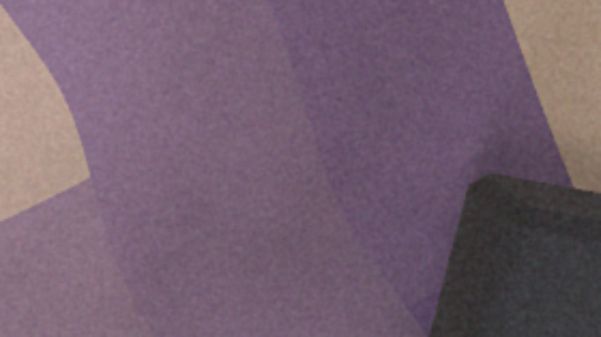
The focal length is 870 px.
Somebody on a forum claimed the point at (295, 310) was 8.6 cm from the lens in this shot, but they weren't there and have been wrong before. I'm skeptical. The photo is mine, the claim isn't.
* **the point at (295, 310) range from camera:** 14.6 cm.
